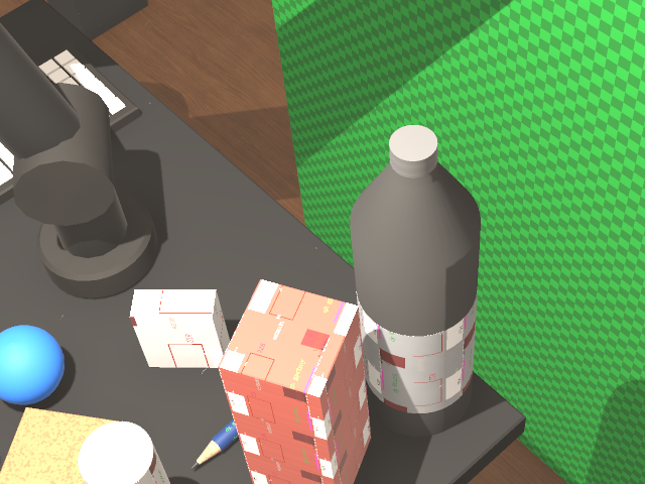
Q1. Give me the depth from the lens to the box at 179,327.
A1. The camera is 93.1 cm from the box at 179,327.

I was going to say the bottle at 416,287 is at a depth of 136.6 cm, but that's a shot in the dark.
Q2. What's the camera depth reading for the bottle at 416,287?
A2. 75.5 cm.

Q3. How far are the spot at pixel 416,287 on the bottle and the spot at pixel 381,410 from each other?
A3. 19.7 cm or so.

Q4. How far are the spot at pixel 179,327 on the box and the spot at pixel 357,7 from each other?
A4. I'd say 62.8 cm.

